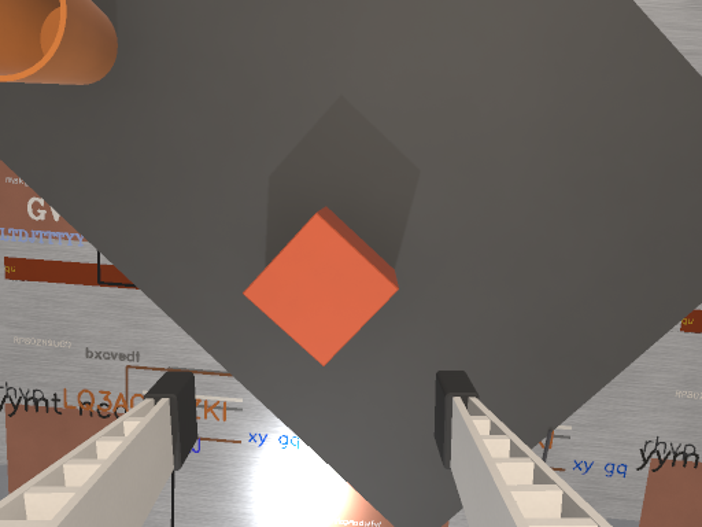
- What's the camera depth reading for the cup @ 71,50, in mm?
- Depth: 280mm.
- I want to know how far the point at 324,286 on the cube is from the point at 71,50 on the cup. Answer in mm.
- It comes to 185mm.
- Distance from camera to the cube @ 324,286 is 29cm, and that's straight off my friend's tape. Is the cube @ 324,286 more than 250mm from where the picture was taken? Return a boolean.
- true
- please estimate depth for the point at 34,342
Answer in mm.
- 369mm.
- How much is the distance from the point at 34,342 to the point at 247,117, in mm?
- 219mm
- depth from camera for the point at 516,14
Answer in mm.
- The camera is 321mm from the point at 516,14.
